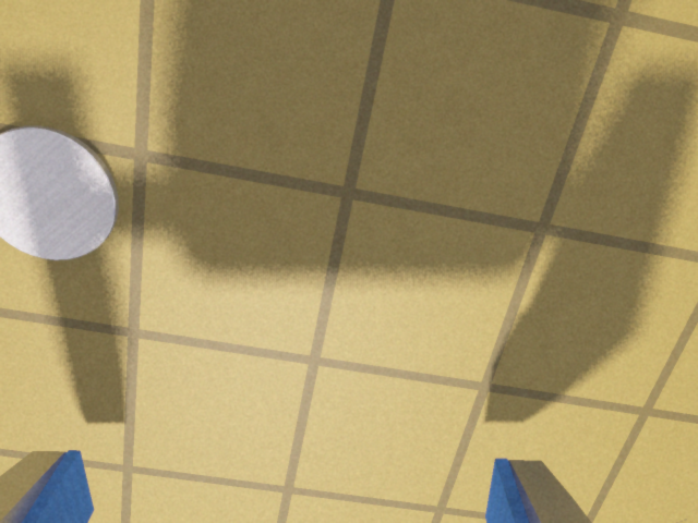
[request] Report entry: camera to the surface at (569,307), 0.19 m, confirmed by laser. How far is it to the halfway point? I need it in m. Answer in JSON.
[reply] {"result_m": 0.095}
